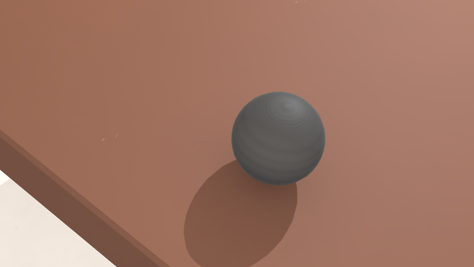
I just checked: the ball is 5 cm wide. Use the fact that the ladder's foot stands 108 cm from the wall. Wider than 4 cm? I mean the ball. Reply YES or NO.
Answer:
YES
